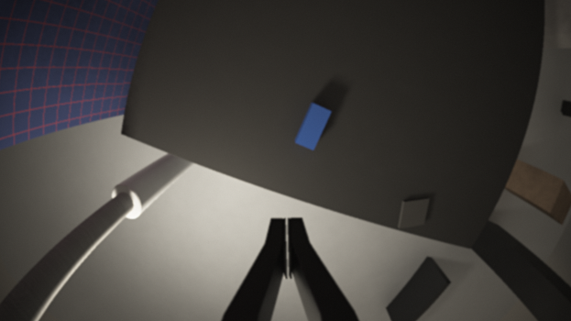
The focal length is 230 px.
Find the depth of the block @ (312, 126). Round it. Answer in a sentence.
The depth is 40 cm.

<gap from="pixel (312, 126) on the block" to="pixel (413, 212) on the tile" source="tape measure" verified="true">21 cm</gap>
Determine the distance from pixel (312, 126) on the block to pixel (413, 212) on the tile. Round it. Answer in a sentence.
It comes to 21 cm.

